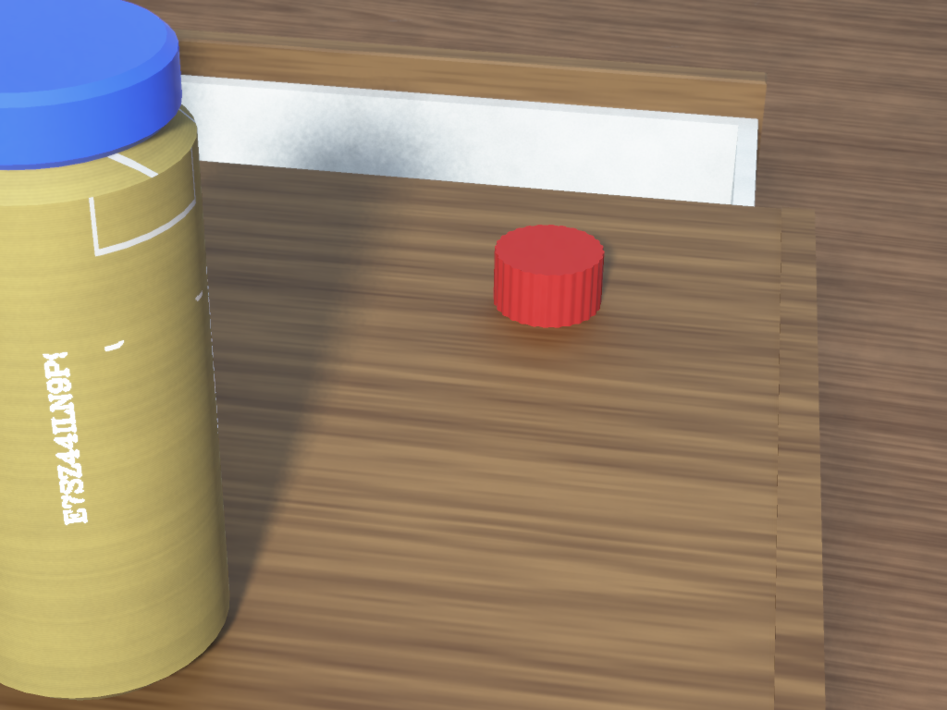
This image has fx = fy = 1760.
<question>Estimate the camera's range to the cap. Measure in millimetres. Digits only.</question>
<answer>521</answer>
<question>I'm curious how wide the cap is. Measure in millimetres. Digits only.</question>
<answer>33</answer>
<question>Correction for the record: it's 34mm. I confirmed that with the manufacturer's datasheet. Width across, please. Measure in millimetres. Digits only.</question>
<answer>34</answer>
